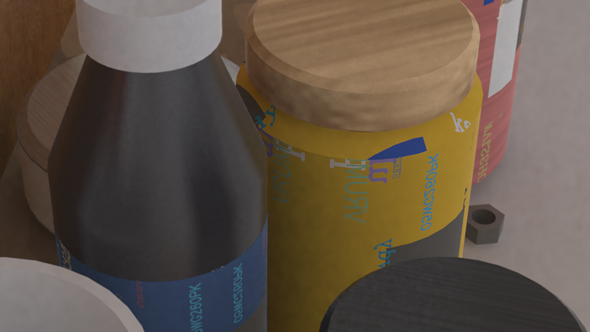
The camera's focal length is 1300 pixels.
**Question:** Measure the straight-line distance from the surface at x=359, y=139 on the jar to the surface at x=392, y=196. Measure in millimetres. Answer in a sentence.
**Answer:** That's roughly 18 millimeters.

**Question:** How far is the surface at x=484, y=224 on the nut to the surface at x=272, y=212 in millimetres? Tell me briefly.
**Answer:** Somewhere around 123 millimeters.

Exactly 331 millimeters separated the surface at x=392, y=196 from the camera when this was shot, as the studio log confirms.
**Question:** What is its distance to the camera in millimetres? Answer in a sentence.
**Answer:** That's 331 millimeters.

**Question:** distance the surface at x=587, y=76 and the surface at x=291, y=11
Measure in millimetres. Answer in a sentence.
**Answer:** I get 215 millimeters.

